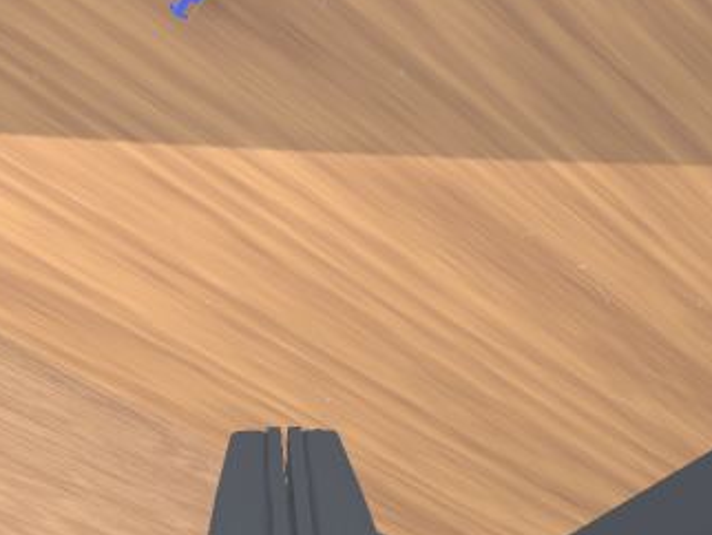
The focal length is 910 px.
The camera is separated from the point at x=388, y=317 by 521 millimetres.
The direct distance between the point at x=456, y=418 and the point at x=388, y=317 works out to 99 millimetres.
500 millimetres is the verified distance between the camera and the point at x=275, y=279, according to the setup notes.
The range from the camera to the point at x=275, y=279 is 500 millimetres.
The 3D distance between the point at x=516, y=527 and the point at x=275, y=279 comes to 284 millimetres.
